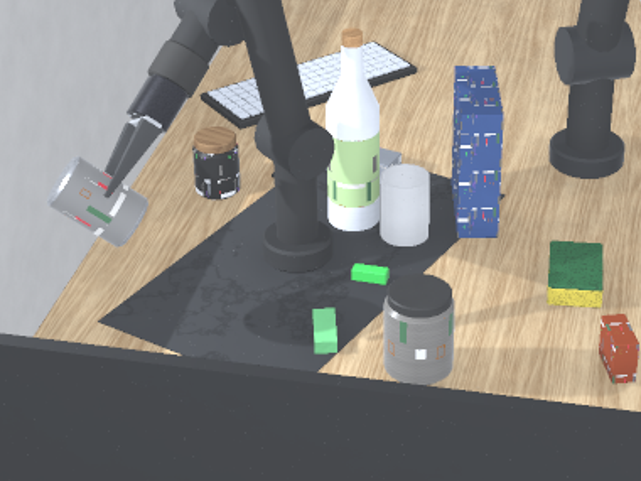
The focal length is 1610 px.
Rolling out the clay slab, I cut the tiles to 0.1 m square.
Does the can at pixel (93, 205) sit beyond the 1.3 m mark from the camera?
Yes
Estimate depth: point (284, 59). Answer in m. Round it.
Approx. 2.1 m
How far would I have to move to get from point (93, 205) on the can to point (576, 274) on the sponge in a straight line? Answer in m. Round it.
Approx. 0.7 m
